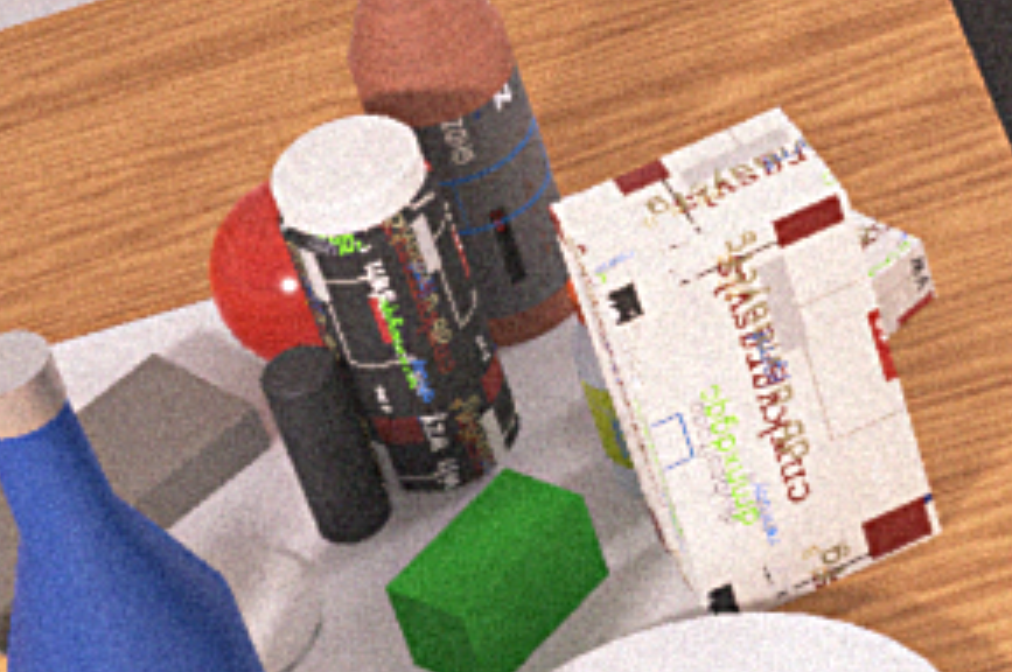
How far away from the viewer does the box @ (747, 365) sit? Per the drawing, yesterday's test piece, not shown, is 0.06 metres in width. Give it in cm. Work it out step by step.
Physical span ≈ 9.8 cm
Edges: (616, 411), (879, 323)
Apparent span = √((879 − 616)² + (411 − 323)²) = 277 px
Focal length ≈ 4450 px
Depth = focal length × physical span / apparent span = 4450 × 9.8 / 277 = 157.4 cm
